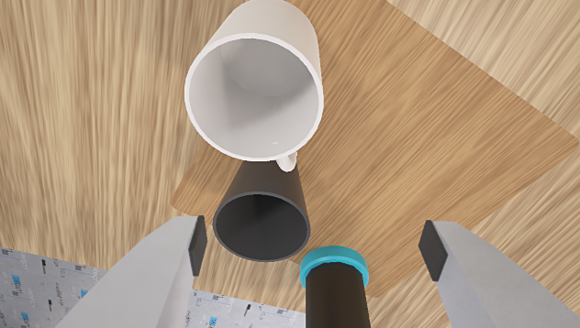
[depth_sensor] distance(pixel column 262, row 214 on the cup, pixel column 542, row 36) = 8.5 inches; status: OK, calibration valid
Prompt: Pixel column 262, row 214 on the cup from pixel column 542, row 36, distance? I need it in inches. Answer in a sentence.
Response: A straight line from pixel column 262, row 214 on the cup to pixel column 542, row 36 would be 8.5 inches long.

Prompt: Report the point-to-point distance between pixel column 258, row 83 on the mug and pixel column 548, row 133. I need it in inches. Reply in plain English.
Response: Straight-line distance, pixel column 258, row 83 on the mug to pixel column 548, row 133: 8.1 inches.

